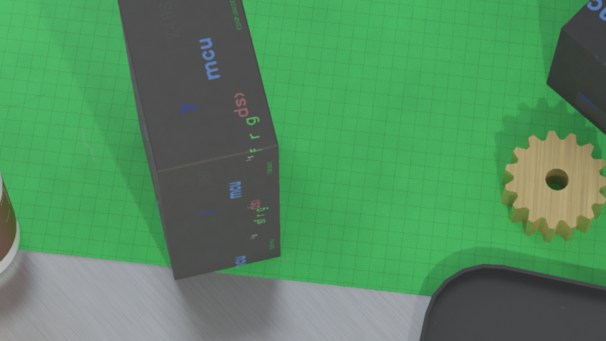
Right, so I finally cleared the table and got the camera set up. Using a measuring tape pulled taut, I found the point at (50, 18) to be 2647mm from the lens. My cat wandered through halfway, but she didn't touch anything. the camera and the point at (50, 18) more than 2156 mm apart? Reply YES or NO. YES
